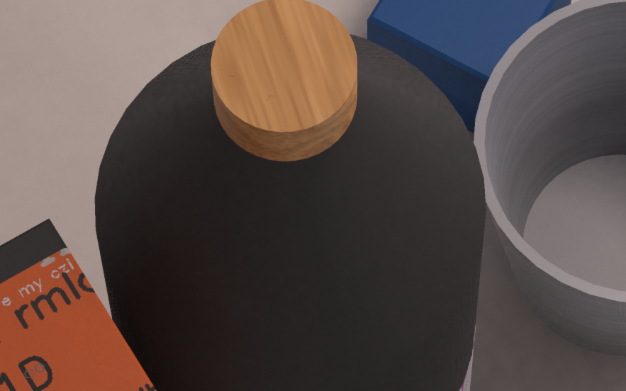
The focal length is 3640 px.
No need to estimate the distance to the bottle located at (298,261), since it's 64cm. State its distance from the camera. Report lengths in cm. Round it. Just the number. 64
